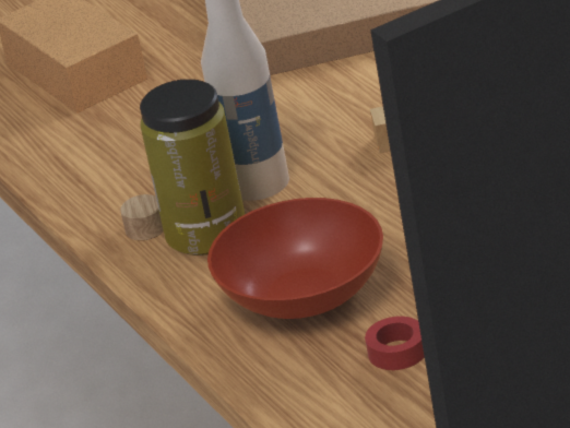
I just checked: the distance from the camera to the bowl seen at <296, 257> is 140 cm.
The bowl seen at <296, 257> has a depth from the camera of 140 cm.
